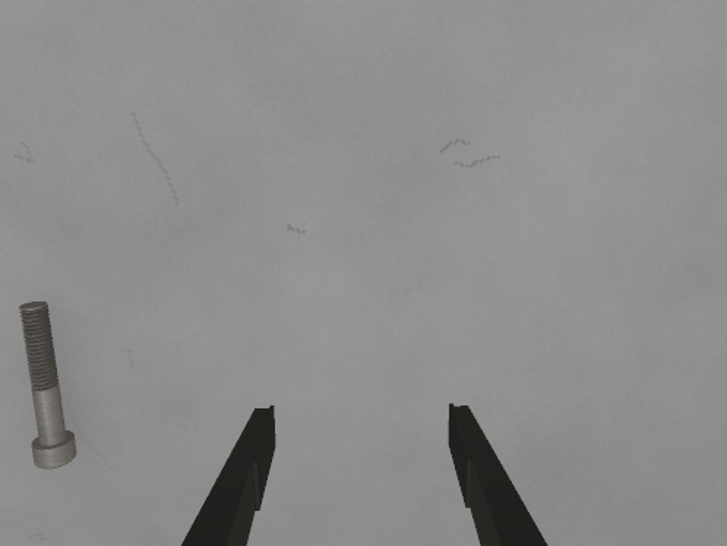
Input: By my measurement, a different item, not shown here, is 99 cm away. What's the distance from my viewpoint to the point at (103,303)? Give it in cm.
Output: 14.2
